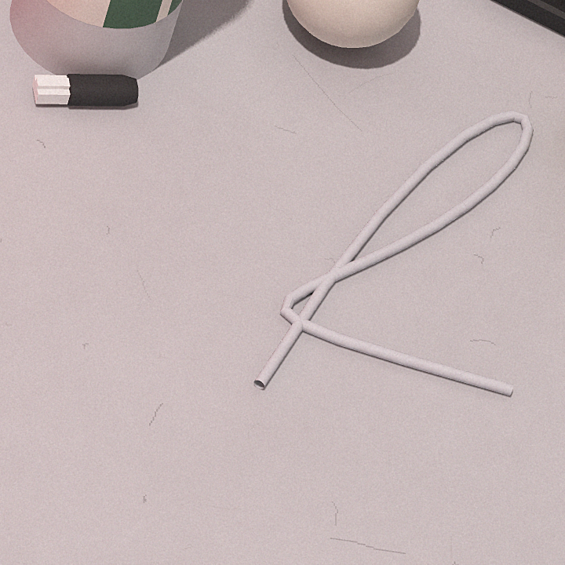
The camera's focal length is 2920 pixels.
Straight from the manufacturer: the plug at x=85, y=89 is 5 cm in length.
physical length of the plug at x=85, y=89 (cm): 5
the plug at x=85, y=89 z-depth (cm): 137
